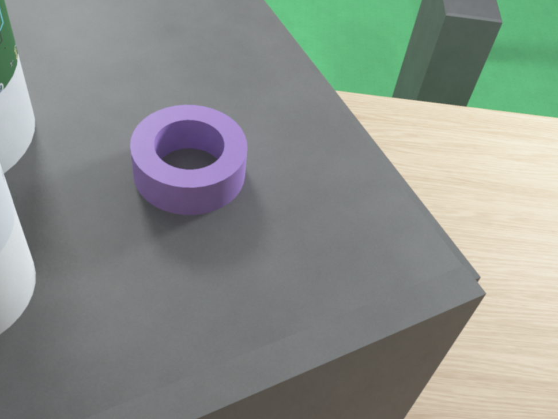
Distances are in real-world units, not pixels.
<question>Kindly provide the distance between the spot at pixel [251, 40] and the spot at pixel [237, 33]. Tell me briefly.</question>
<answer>Close to 1 centimetre.</answer>
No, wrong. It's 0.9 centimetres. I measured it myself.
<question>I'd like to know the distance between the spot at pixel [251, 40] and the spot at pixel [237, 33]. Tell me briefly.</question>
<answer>That's given as 0.9 centimetres.</answer>
